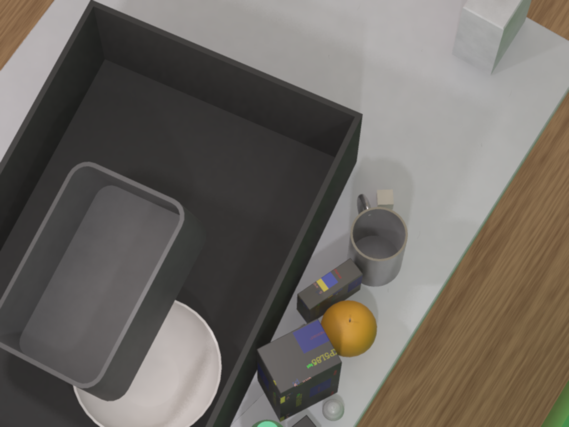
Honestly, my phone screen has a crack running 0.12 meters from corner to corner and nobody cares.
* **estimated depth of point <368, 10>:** 2.47 meters
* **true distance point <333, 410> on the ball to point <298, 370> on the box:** 0.14 meters
